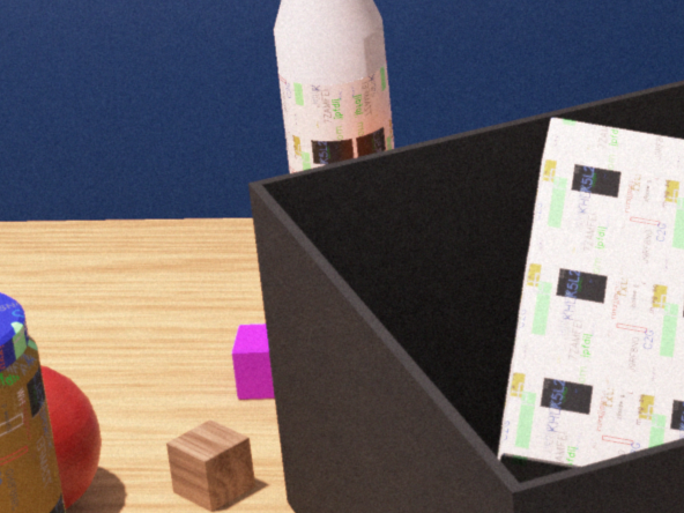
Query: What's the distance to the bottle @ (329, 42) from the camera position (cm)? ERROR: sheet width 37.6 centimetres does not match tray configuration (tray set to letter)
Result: 138.5
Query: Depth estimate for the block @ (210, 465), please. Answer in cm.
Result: 122.1
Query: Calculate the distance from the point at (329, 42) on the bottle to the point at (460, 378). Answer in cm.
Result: 24
